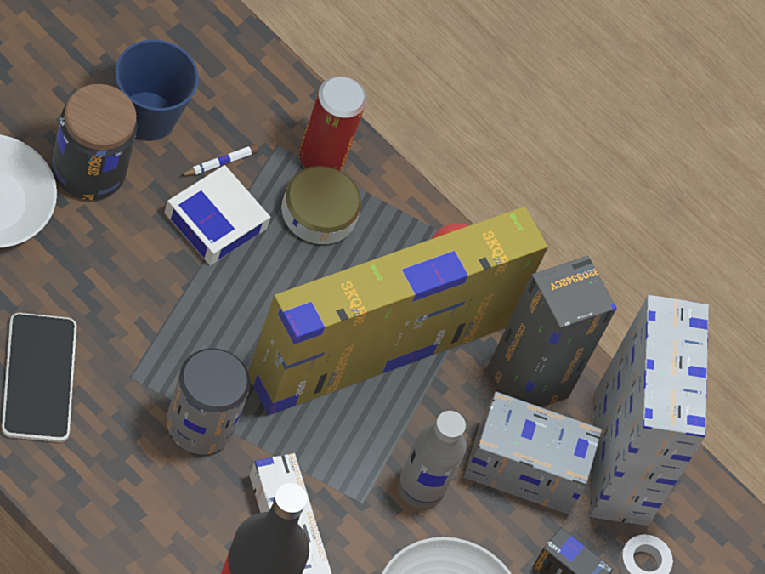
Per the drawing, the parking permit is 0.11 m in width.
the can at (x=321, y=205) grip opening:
0.08 m.
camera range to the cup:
3.51 m.
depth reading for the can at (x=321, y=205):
3.45 m.
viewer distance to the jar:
3.34 m.
